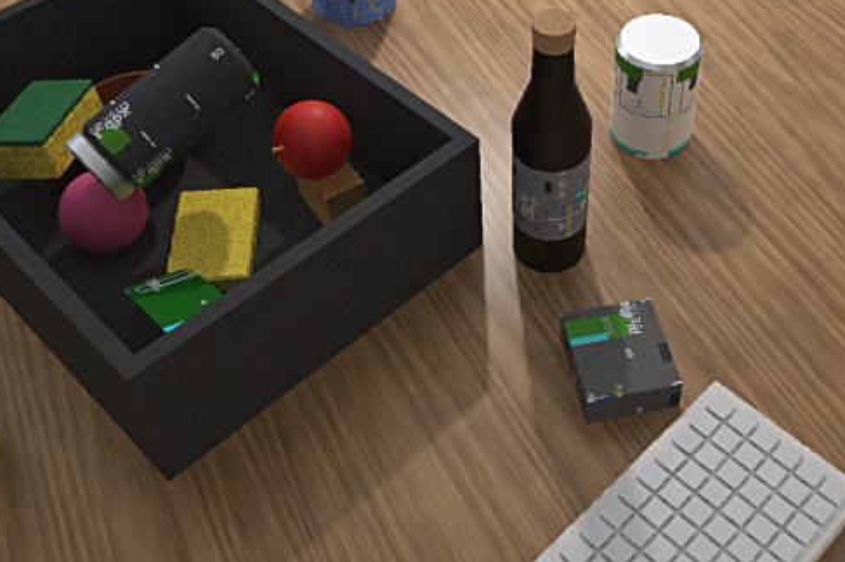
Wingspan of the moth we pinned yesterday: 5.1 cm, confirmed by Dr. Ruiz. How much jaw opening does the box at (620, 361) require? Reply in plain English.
About 7.3 cm across.
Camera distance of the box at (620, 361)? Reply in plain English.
83.3 cm, roughly.
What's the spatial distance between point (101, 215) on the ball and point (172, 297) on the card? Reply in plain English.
Straight line: 9.6 cm.
